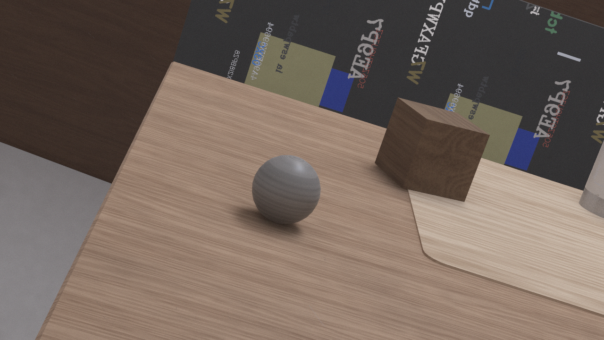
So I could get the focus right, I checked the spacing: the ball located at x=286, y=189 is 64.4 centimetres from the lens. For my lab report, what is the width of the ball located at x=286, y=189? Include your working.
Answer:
Distance from the camera = 64.4 cm, as given
Edge pixels: (252, 189), (320, 189)
Size in pixels = 320 - 252 = 68 px
Focal length ≈ 1130 px
True size = distance from the camera × size in pixels / focal length = 64.4 × 68 / 1130 = 3.9 cm
